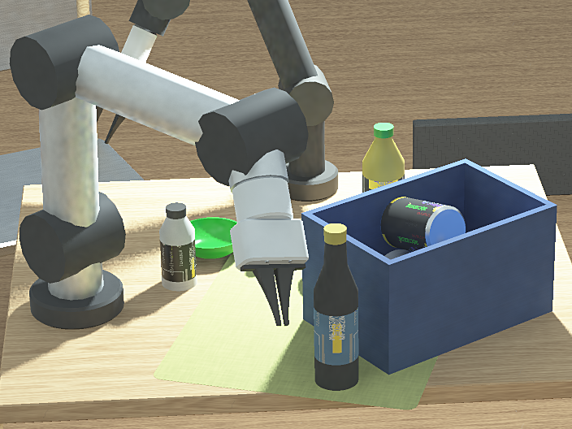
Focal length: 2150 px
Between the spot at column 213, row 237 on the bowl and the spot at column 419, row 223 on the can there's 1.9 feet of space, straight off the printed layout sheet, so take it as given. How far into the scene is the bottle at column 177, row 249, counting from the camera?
around 14 feet
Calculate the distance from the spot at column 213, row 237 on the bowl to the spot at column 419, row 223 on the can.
1.9 feet
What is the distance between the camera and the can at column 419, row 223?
around 13.4 feet
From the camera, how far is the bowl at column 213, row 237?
around 14.7 feet
